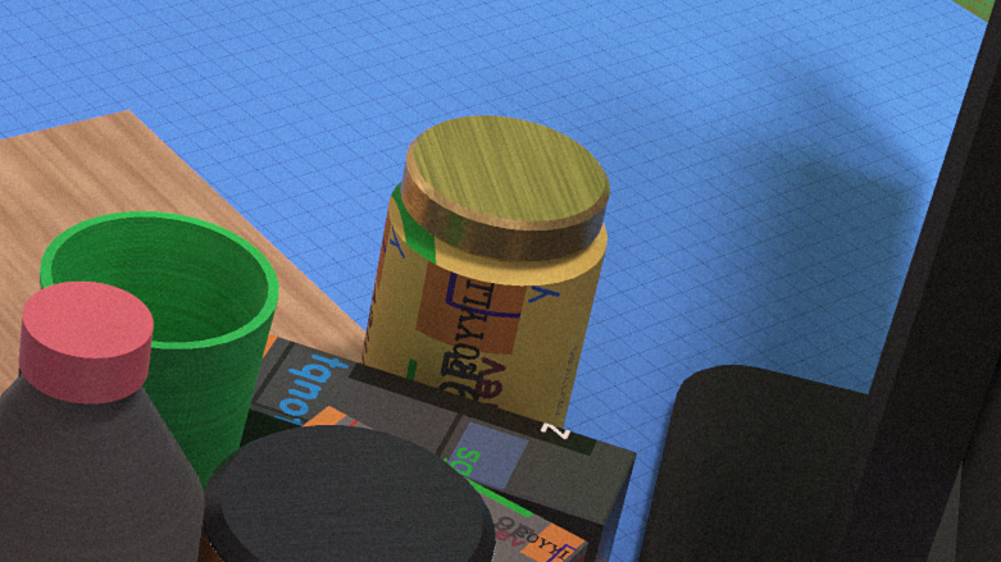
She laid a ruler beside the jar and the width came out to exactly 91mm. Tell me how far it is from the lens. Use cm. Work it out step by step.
Physical span ≈ 9.1 cm (given)
Edge pixels: (383, 236), (596, 286)
Span in the image = √((596 − 383)² + (286 − 236)²) = 219 px
Focal length ≈ 2740 px
Distance from the camera = focal length × physical span ÷ span in the image = 2740 × 9.1 ÷ 219 = 113.9 cm
